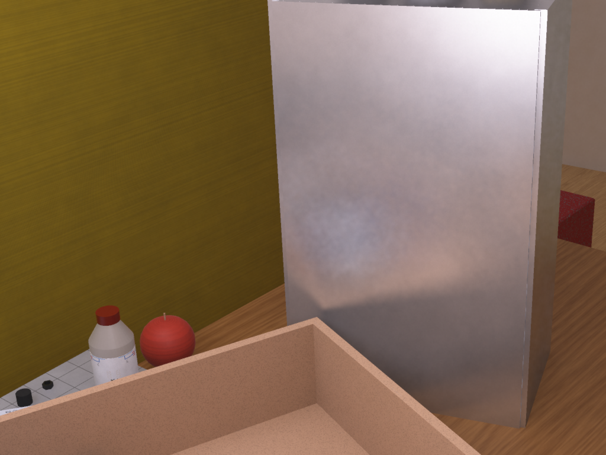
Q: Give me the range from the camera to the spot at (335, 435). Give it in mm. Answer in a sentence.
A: The camera sees the spot at (335, 435) at a depth of 1245mm.
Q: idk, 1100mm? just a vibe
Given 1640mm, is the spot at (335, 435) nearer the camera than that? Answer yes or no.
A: Yes.
